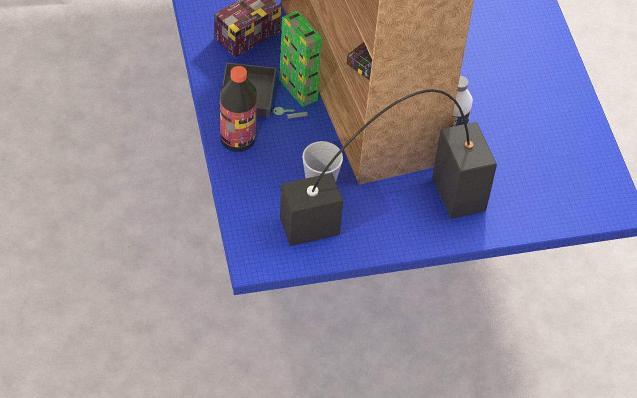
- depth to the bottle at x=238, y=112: 2.93 m
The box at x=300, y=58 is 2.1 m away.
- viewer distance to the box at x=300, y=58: 2.1 m
